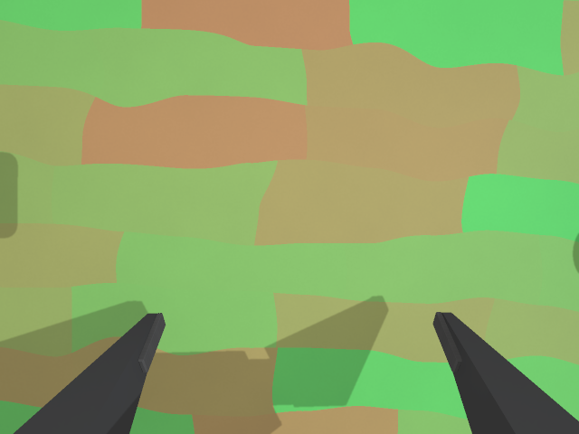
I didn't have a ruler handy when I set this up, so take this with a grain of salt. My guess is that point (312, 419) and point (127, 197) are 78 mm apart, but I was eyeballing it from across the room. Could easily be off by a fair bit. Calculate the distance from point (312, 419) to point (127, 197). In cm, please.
10.6 centimetres

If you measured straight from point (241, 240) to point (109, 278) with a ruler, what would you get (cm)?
4.8 centimetres

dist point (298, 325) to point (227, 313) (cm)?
2.6 centimetres

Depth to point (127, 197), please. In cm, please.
12.8 centimetres

